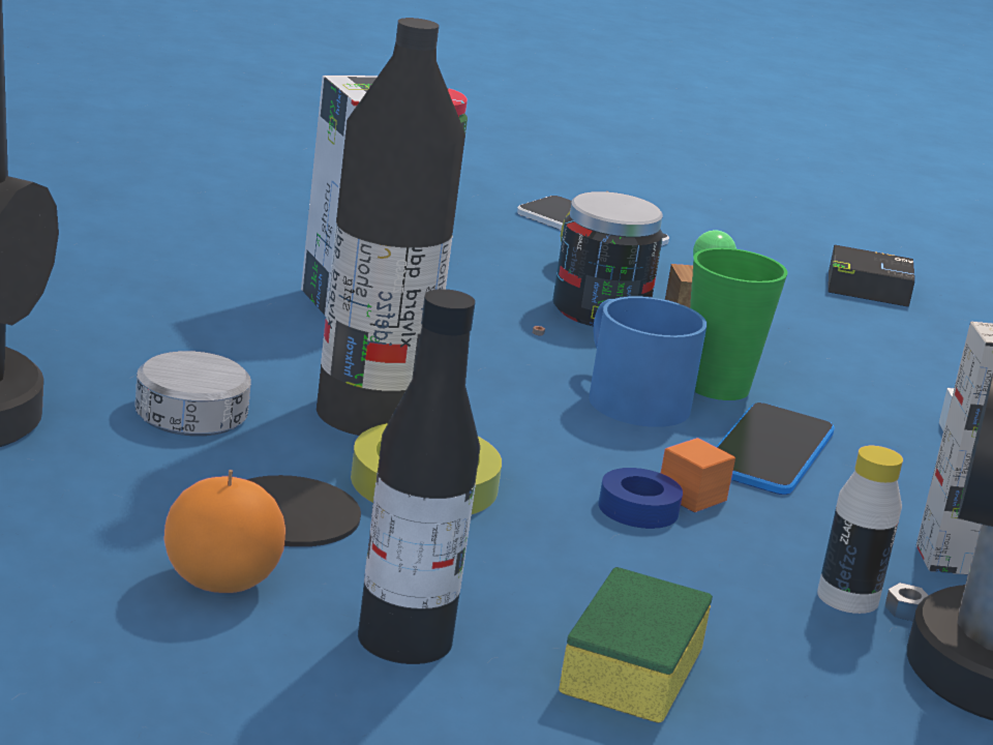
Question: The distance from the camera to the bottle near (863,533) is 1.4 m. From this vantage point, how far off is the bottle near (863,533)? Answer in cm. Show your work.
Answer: Distance = 140.0 cm, as given
There's nothing to calculate: the depth is 140.0 cm.
